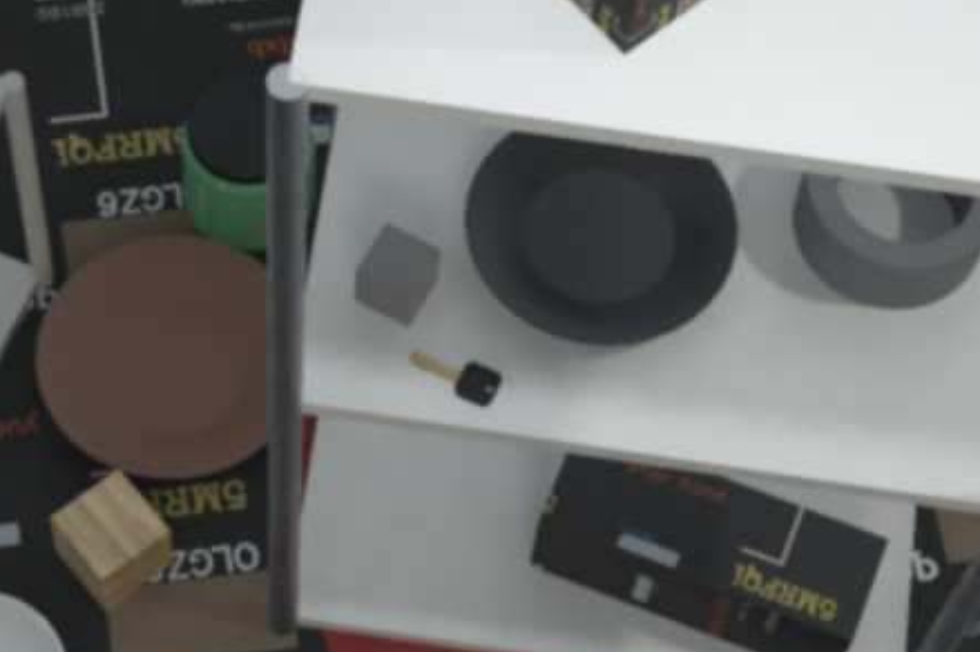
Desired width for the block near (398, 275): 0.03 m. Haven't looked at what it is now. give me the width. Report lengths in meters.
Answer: about 0.04 m
